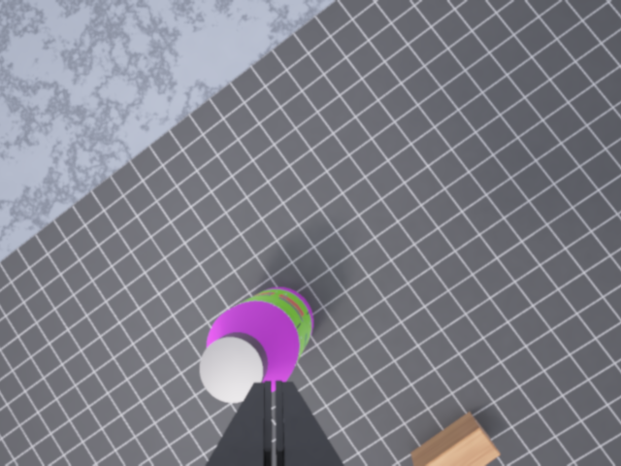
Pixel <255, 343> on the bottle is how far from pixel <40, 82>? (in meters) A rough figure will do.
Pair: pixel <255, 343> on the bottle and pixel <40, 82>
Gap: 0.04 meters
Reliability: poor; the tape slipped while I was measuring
My estimate is 1.48 meters.
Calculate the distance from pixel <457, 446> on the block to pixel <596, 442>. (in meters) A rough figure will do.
roughly 0.1 meters
